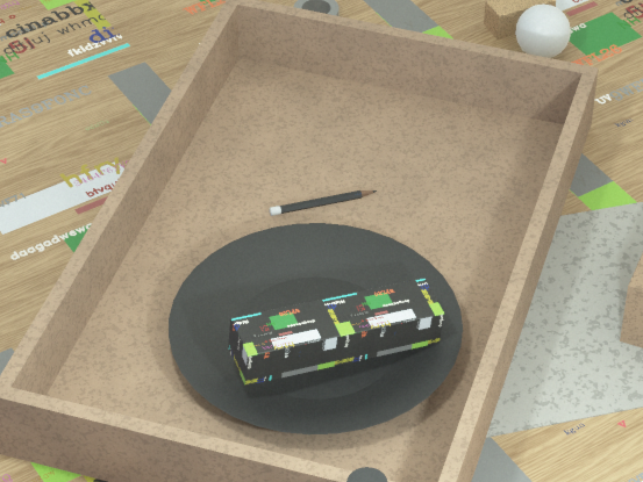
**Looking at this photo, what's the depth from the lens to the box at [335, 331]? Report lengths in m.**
1.75 meters

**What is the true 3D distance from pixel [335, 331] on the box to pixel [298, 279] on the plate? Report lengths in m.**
0.14 meters

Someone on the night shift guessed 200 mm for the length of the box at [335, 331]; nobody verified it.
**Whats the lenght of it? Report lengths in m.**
0.19 meters

